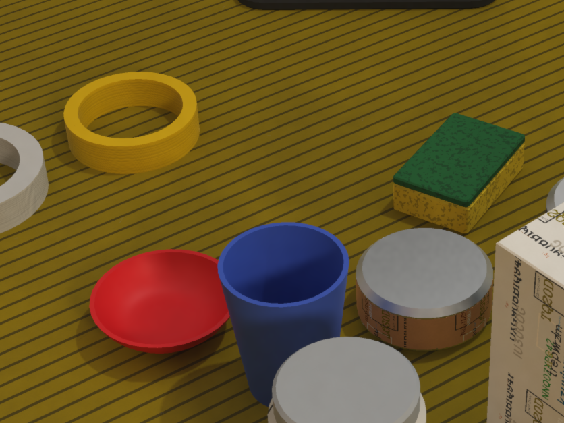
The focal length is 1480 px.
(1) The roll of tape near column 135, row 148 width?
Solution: 9.4 cm
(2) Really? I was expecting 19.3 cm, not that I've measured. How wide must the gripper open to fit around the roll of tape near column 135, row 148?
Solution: 9.4 cm
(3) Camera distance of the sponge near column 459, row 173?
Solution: 99.3 cm
